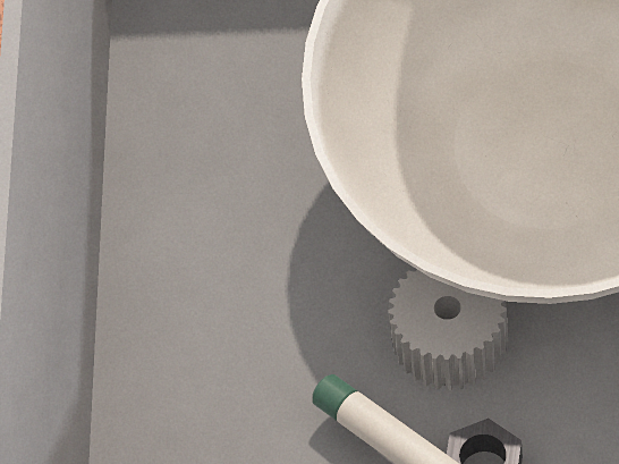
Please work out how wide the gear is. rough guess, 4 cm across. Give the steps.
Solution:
Distance ≈ 105.3 cm
Edges: (389, 316), (501, 356)
Size in pixels = sqrt((501 - 389)^2 + (356 - 316)^2) = 119 px
Focal length ≈ 2930 px
True size = distance * size in pixels / focal length = 105.3 * 119 / 2930 = 4.3 cm
